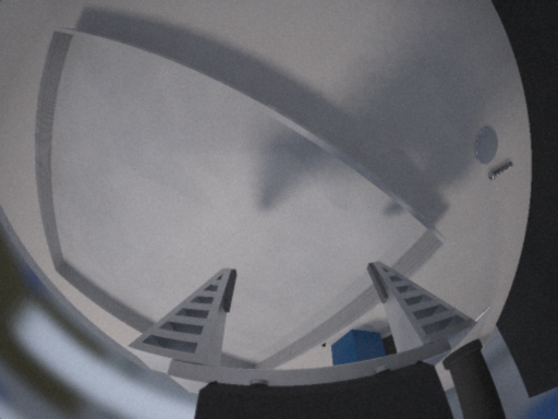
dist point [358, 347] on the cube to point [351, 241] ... 117 mm
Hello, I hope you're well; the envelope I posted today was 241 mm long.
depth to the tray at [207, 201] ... 119 mm
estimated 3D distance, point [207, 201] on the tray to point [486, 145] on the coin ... 181 mm
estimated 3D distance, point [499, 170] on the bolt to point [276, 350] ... 265 mm
